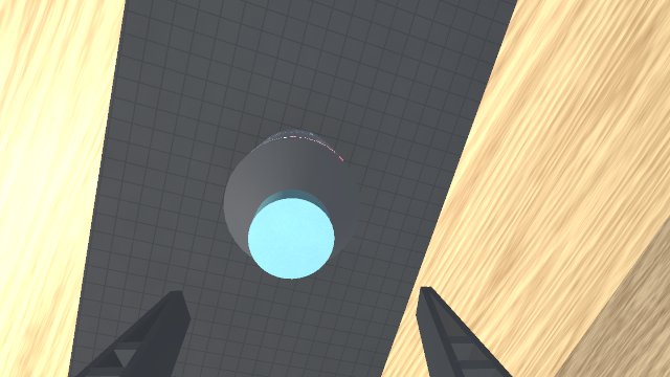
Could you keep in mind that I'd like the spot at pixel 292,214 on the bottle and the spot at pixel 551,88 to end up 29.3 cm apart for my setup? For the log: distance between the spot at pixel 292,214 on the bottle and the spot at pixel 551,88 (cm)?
23.9 cm
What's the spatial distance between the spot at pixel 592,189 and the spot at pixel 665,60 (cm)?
10.9 cm
